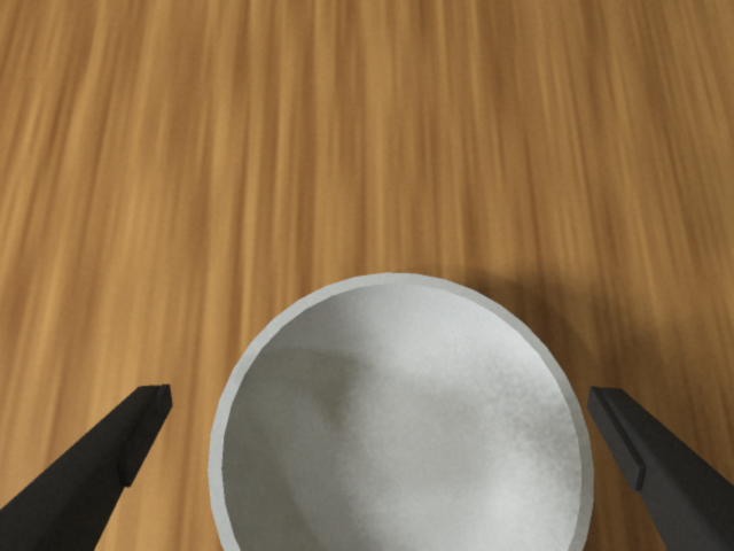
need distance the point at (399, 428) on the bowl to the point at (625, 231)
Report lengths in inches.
3.8
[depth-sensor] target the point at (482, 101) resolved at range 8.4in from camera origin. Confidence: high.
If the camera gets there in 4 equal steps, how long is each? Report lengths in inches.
2.1
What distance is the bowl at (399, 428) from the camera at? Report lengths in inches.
6.5
